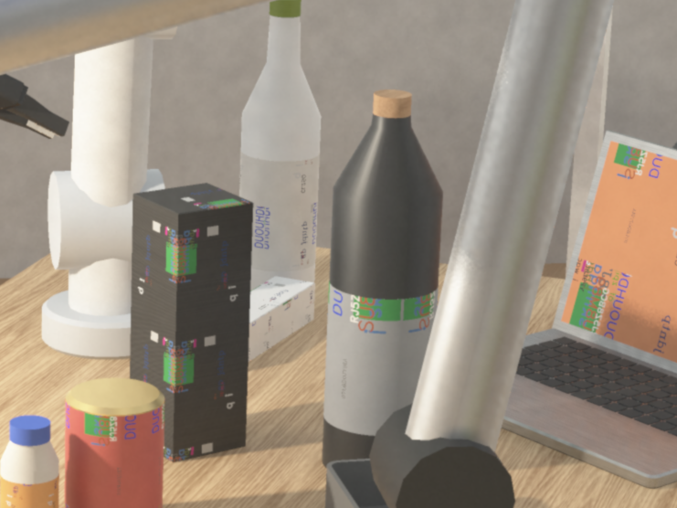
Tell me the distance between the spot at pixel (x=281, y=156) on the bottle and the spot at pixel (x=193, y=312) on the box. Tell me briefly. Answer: About 41cm.
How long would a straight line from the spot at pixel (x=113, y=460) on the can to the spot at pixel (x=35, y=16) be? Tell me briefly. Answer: 45cm
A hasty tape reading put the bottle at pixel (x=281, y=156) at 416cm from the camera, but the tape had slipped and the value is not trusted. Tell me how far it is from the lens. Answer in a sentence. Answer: I'd estimate 242cm.
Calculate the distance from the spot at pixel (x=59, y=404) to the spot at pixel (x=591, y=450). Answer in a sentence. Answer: The distance is about 46cm.
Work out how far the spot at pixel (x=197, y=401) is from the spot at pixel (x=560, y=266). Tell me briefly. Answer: Estimated: 319cm.
